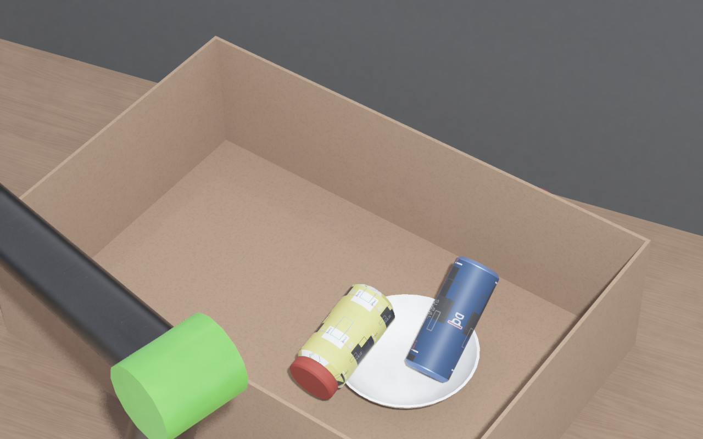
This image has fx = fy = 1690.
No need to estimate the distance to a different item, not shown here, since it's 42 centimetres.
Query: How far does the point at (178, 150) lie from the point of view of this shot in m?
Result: 2.08 metres
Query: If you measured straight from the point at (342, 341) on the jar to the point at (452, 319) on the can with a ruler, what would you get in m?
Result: 0.13 metres
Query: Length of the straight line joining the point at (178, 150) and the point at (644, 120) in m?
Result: 0.65 metres
